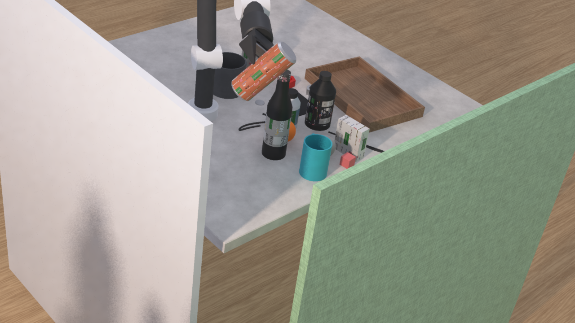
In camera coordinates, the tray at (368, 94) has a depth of 2.4 metres.
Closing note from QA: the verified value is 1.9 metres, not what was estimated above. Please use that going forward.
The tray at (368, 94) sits 1.9 metres from the camera.
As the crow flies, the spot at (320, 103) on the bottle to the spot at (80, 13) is 1.8 metres.
